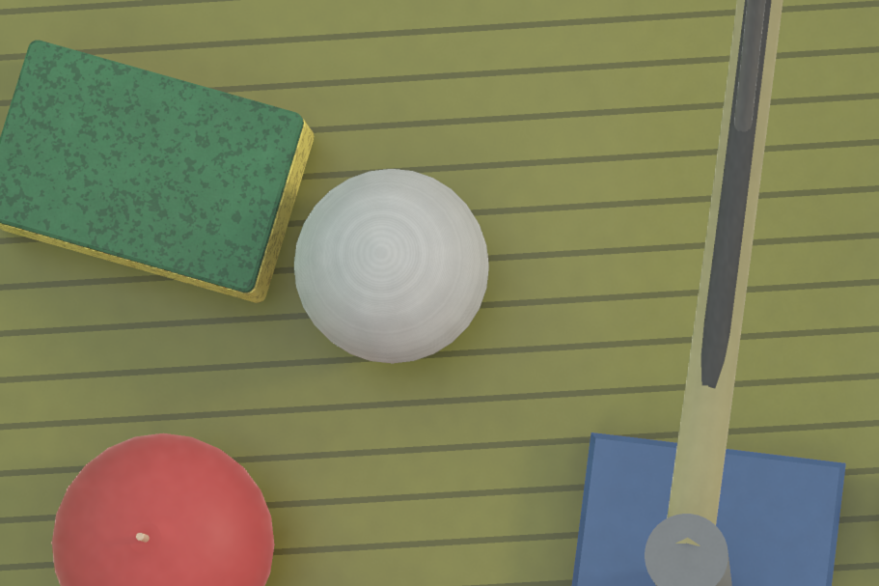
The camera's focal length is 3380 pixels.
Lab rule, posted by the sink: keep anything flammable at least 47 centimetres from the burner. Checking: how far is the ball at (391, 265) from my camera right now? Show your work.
Actual span ≈ 6.5 cm
Opposite edges: (323, 333), (459, 197)
Span in the image = √((459 − 323)² + (333 − 197)²) = 192 px
Distance = focal length × actual span ÷ span in the image = 3380 × 6.5 ÷ 192 = 114.4 cm
